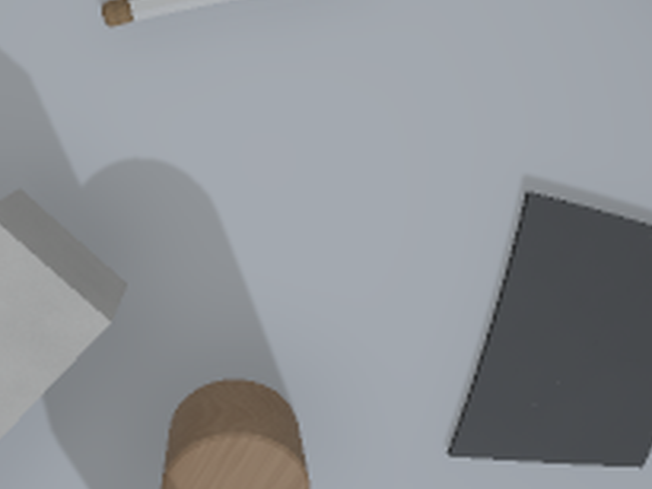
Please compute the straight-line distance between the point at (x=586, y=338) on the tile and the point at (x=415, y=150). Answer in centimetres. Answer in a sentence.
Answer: It comes to 10.1 cm.
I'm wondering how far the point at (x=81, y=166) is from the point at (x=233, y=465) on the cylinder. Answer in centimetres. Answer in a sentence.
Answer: It comes to 10.6 cm.
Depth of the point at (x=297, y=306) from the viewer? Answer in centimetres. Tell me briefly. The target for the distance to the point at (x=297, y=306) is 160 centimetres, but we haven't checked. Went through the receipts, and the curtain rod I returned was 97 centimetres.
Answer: Approximately 20.8 cm.
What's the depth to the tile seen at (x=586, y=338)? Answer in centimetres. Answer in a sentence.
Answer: It's roughly 22.7 cm from the lens.
